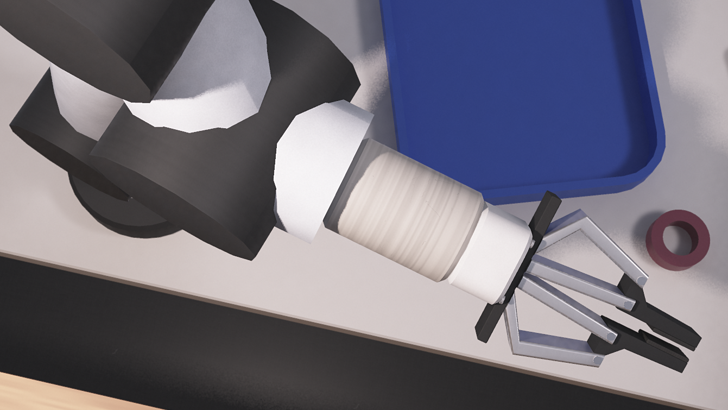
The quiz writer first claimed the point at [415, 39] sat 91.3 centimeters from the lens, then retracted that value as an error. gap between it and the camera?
approx. 101.6 centimeters

